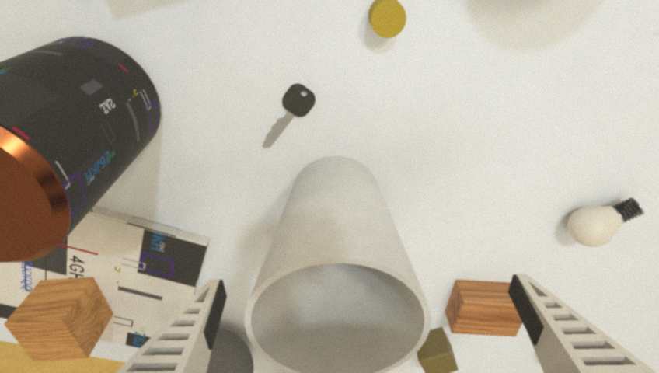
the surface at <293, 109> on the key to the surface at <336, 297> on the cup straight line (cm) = 11.9
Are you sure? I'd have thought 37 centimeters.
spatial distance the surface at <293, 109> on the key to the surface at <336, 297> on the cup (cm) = 11.9
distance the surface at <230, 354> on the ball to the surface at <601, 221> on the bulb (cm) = 28.8
